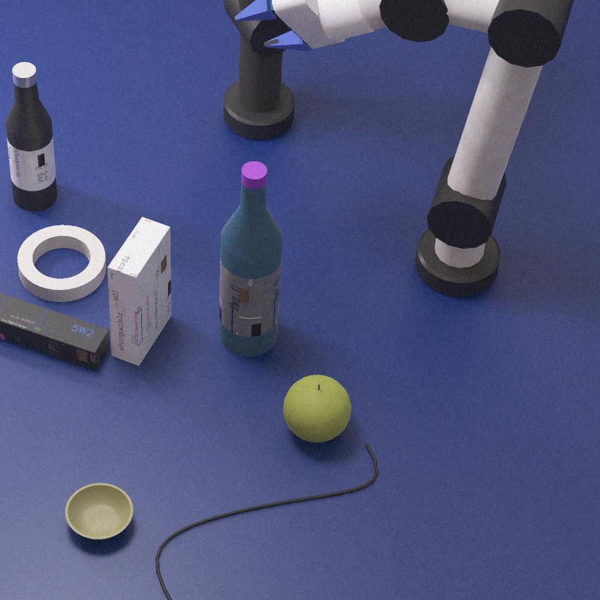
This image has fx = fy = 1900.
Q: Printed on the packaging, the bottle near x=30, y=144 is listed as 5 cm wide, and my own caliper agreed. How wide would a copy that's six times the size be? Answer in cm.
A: 30 cm
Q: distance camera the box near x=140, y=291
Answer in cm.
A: roughly 200 cm
